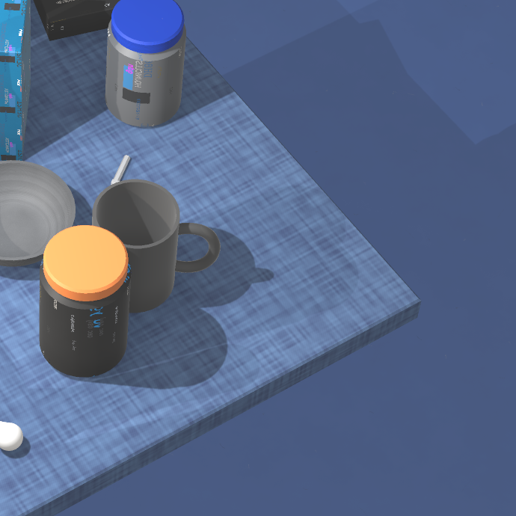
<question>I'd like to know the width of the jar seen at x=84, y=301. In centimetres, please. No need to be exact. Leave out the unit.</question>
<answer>7</answer>
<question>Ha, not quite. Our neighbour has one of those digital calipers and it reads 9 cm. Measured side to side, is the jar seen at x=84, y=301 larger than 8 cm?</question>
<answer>Yes</answer>
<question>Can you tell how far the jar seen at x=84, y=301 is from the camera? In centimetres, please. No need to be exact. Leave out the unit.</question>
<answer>218</answer>
